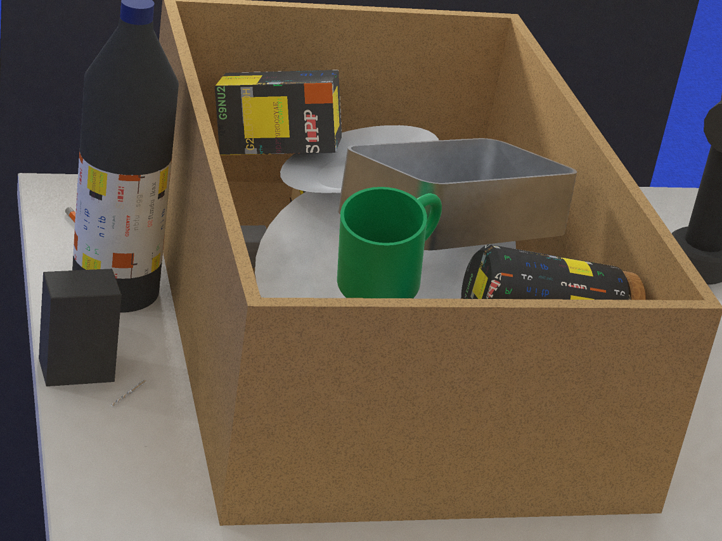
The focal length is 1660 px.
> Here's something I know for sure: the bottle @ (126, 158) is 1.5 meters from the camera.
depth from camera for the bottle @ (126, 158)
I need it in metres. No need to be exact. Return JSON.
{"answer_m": 1.5}
